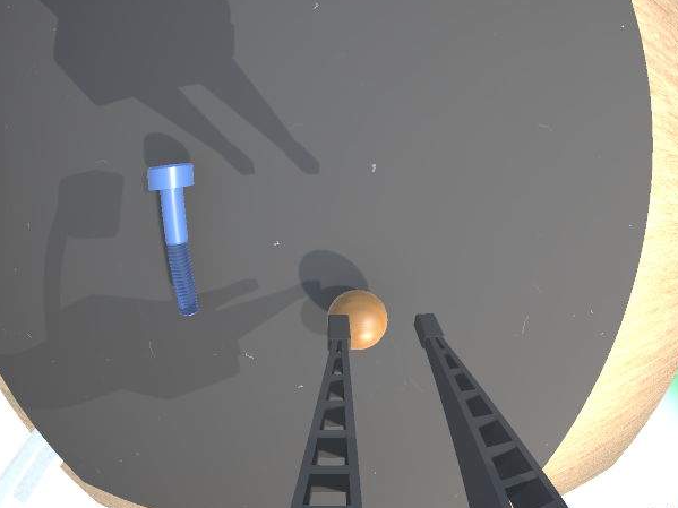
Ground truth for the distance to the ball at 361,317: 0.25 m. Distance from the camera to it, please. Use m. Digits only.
0.25

